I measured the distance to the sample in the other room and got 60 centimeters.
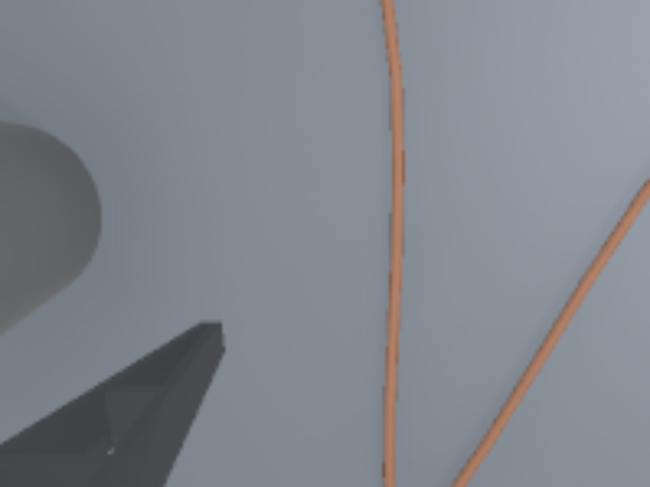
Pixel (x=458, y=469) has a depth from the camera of 24.7 centimeters.
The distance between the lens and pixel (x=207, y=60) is 24.2 centimeters.
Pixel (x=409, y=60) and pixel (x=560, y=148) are 4.5 centimeters apart.
